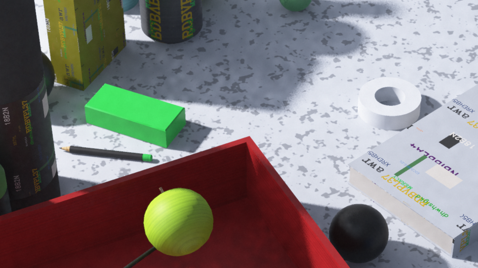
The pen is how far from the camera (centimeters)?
134.8cm

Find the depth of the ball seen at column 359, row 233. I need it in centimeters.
119.5cm

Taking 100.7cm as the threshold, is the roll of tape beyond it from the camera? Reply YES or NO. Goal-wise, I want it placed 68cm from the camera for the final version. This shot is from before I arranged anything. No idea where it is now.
YES

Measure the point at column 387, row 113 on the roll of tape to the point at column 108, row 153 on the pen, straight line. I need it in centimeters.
29cm

